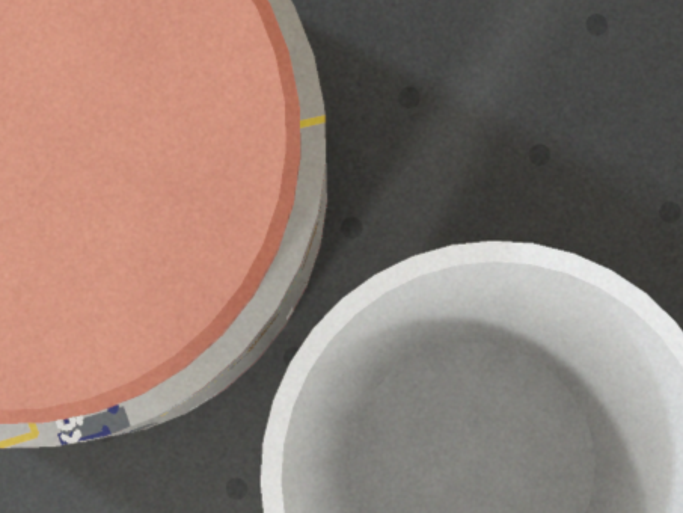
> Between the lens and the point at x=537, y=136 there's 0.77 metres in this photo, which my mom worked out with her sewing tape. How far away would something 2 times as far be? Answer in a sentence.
That would be 1.54 metres.
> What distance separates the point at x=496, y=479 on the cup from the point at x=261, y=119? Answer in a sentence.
It comes to 0.172 metres.
